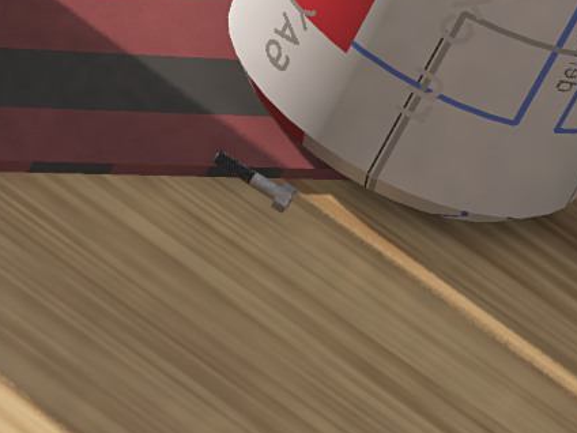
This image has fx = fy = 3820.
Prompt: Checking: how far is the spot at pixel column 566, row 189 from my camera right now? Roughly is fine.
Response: about 75 cm

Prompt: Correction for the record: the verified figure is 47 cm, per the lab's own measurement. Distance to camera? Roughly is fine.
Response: 47 cm

